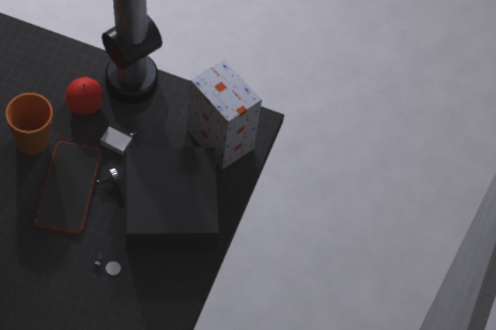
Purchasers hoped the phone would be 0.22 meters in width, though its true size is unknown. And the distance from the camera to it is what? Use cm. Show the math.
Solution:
Real size ≈ 7.7 cm
Edges: (46, 182), (91, 193)
Size in the image = √((91 - 46)² + (193 - 182)²) = 46 px
Focal length ≈ 1390 px
Distance = focal length × real size / size in the image = 1390 × 7.7 / 46 = 232.7 cm
